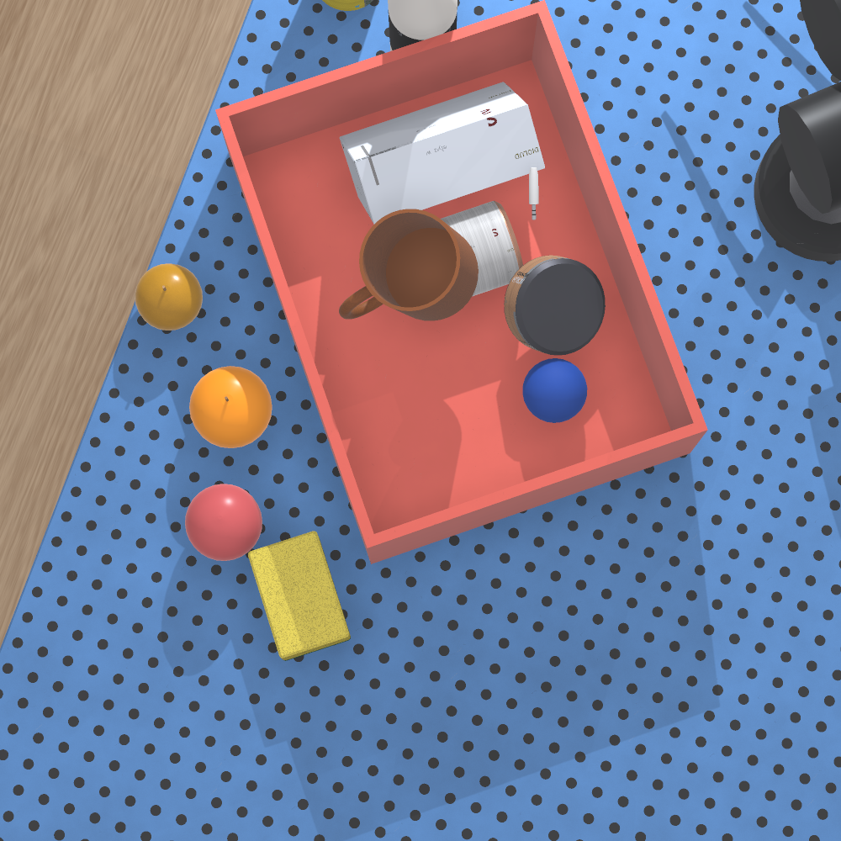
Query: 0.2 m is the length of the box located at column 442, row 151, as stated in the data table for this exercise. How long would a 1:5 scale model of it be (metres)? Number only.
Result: 0.04
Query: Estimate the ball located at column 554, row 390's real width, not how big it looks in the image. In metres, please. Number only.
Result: 0.07
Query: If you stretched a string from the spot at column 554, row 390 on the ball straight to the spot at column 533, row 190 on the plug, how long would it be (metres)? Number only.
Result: 0.21
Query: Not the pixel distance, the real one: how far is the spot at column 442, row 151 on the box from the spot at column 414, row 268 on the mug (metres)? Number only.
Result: 0.13
